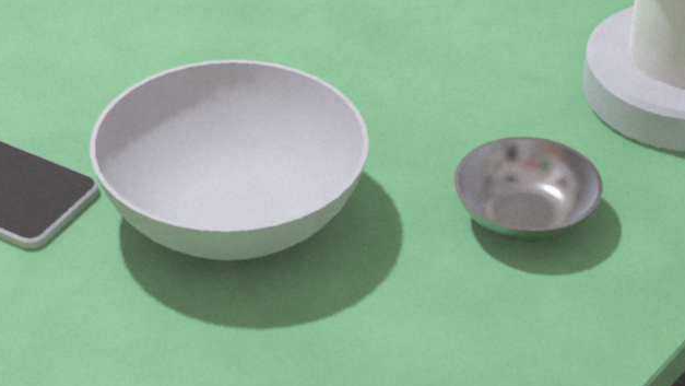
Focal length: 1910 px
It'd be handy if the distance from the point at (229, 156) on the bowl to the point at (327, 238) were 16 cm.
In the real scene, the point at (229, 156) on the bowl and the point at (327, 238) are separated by 10 cm, point to point.
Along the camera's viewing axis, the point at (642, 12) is 129.6 cm out.
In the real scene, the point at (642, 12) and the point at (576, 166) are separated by 12.3 cm, point to point.
